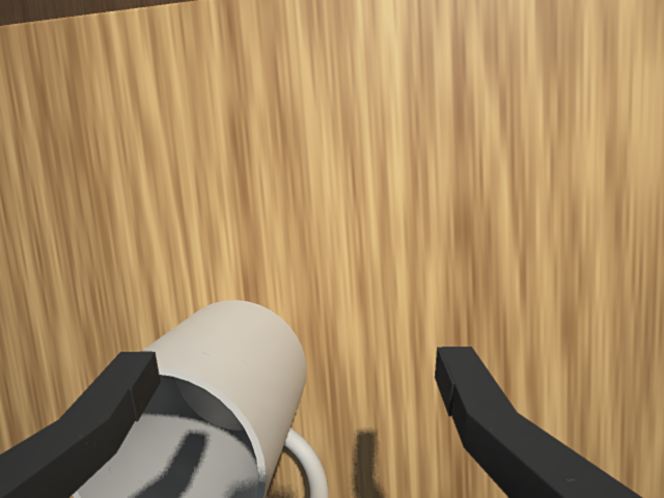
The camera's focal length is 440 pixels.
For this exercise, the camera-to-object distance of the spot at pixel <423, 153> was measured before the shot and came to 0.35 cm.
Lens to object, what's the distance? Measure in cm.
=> I think there's been a mix-up: it looks like 24.1 cm, not 0.35 cm.
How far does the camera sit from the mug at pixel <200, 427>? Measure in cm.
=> 26.8 cm
